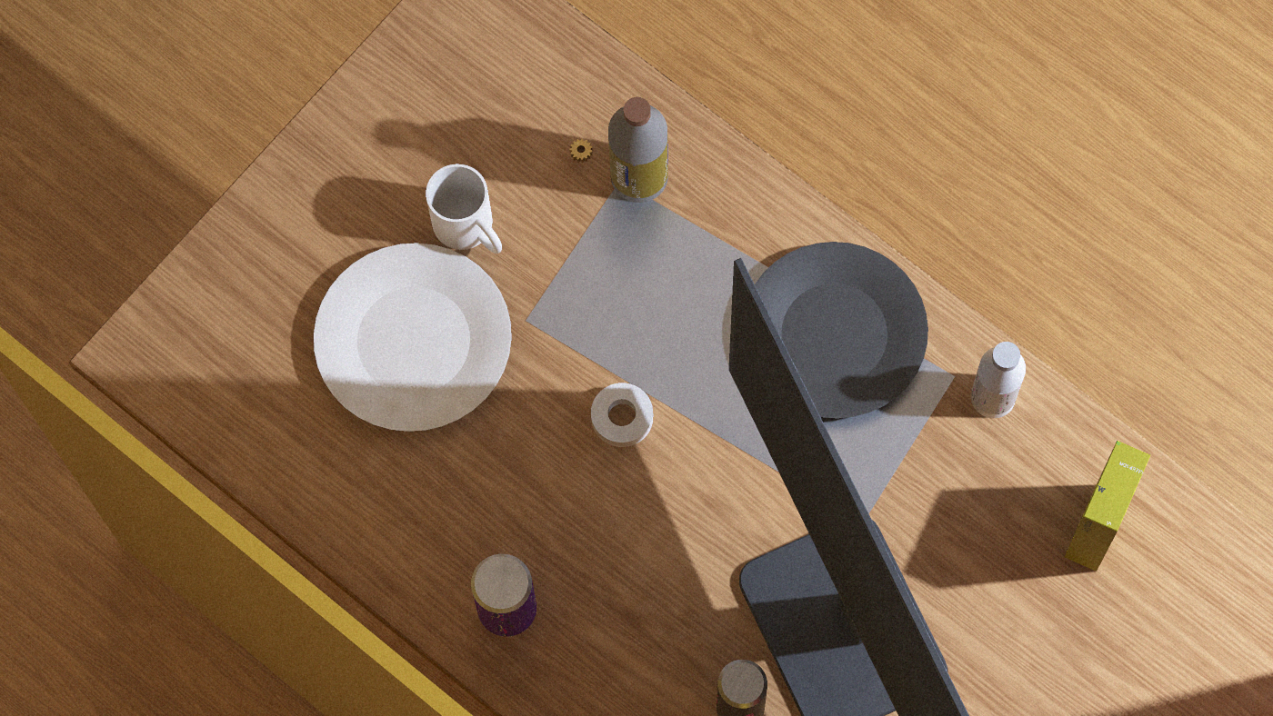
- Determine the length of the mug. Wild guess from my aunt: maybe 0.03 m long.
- 0.1 m.
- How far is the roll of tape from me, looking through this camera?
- 3.58 m.
